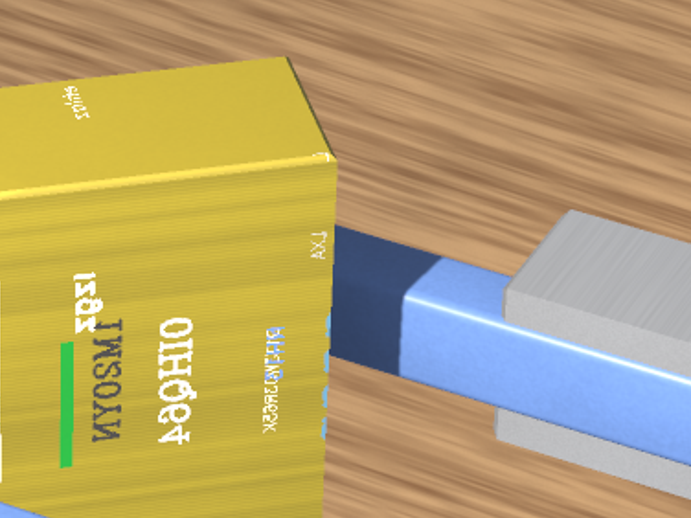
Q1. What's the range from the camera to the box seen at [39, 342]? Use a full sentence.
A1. The z-distance from the camera to the box seen at [39, 342] is 67 centimeters.

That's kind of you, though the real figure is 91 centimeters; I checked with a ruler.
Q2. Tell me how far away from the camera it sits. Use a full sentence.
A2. Measured from the camera, the box seen at [39, 342] is 91 centimeters away.

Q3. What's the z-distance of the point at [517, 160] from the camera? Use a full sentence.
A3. The z-distance from the camera to the point at [517, 160] is 298 centimeters.

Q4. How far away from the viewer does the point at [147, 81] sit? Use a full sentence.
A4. The range from the camera to the point at [147, 81] is 92 centimeters.

